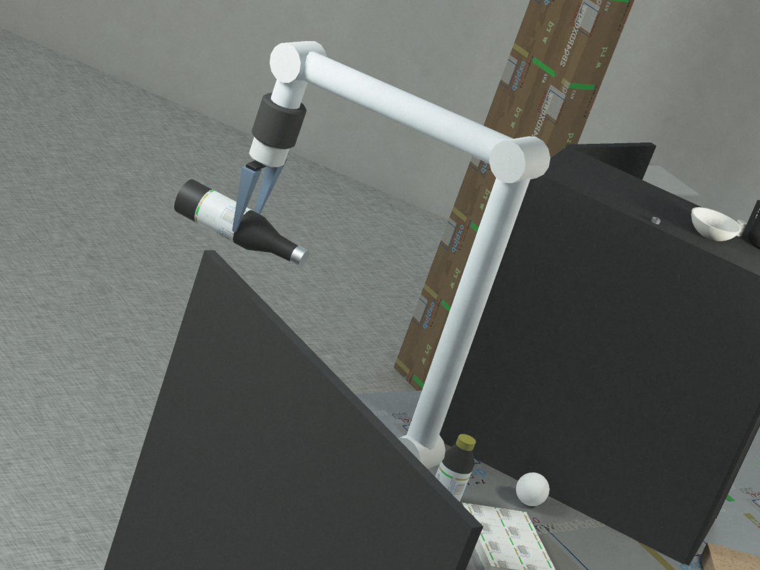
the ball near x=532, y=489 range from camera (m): 3.21
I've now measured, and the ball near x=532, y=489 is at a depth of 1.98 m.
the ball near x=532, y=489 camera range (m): 1.98
